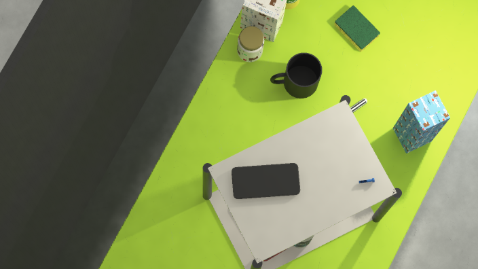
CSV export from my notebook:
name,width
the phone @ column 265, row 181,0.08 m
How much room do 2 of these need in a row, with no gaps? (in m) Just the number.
0.16
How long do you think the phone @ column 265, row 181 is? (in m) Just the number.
0.17
